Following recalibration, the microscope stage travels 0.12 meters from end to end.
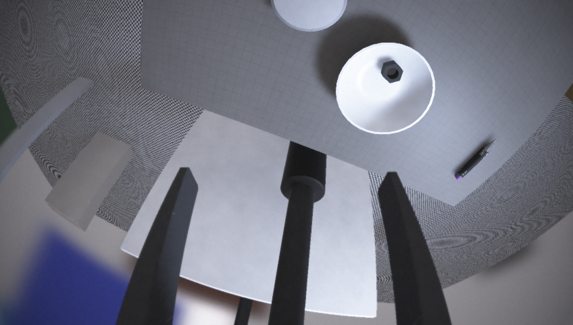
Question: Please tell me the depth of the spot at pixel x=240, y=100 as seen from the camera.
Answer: 0.355 meters

